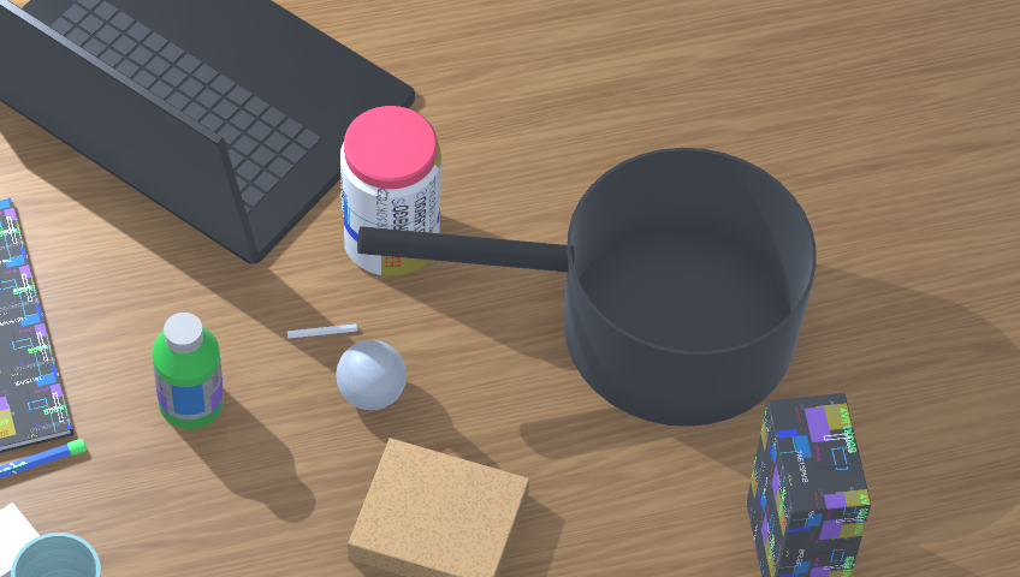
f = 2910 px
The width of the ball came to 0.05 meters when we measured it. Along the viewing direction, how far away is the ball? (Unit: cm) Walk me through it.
Physical size = 5.0 cm, as given
Edges: (337, 375), (405, 375)
Size in the image = 405 - 337 = 68 px
Distance = focal length × physical size / size in the image = 2910 × 5.0 / 68 = 214.0 cm
